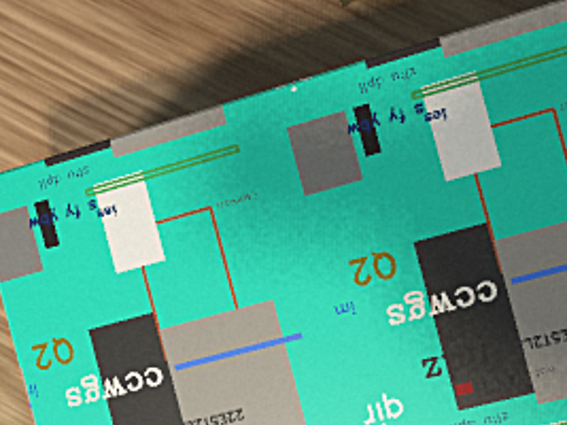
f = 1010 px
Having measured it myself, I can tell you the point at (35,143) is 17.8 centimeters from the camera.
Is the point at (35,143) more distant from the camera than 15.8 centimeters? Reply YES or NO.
YES

